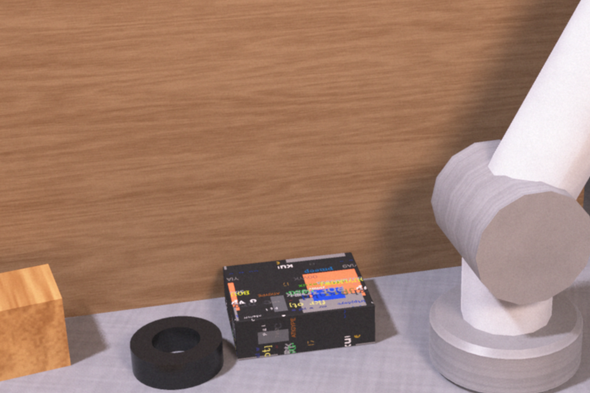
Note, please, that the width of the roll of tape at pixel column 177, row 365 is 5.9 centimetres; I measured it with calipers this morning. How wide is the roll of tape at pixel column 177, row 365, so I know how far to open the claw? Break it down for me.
Physical size = 5.9 cm, as given
There's nothing to calculate: the width is 5.9 cm.
